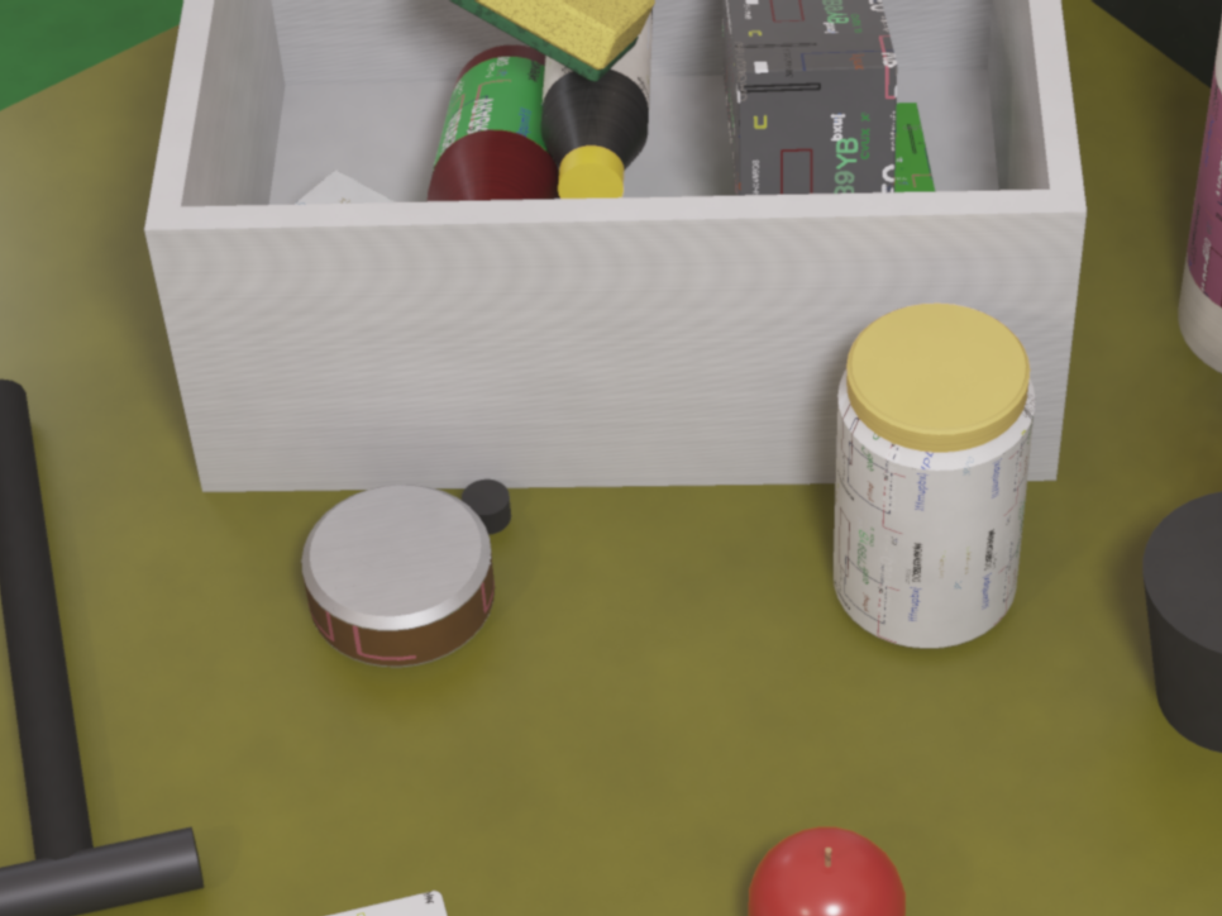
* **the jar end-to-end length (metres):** 0.16
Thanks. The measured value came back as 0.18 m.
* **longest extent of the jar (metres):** 0.18
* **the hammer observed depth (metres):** 1.47
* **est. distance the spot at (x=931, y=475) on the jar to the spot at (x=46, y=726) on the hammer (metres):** 0.46
